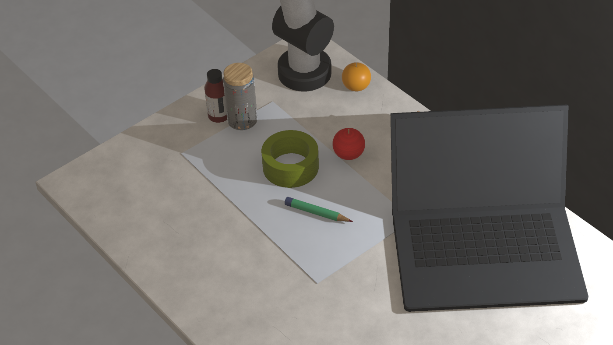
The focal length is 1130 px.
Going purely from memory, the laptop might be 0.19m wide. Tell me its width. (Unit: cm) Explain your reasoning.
Depth ≈ 211.2 cm
Edges: (392, 212), (565, 203)
Size in pixels = √((565 − 392)² + (212 − 203)²) = 173 px
Real size = depth × size in pixels / focal length = 211.2 × 173 / 1130 = 32.3 cm
